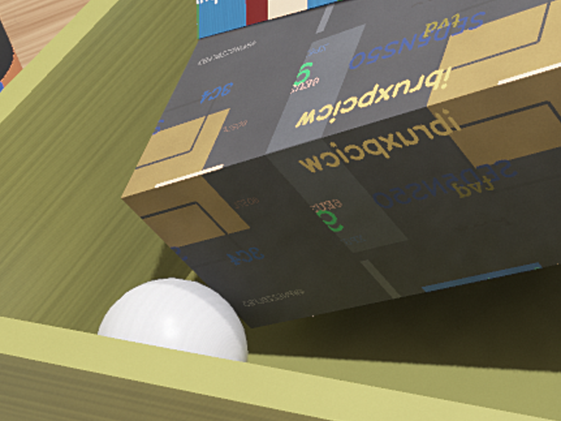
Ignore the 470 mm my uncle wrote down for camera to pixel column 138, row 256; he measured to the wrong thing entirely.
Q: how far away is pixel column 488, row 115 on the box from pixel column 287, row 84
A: roughly 88 mm
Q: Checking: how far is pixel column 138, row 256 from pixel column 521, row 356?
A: roughly 151 mm
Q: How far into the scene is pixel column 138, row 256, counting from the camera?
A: roughly 560 mm
